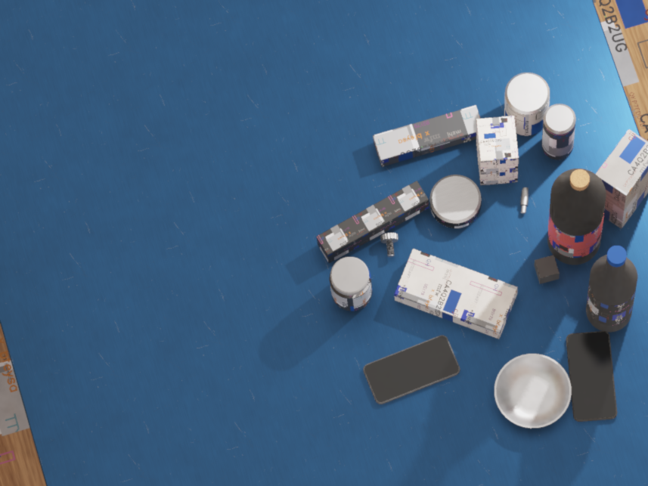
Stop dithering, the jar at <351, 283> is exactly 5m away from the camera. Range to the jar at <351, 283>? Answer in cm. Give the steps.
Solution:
Distance = 500.0 cm, as given
So the depth is 500.0 cm.
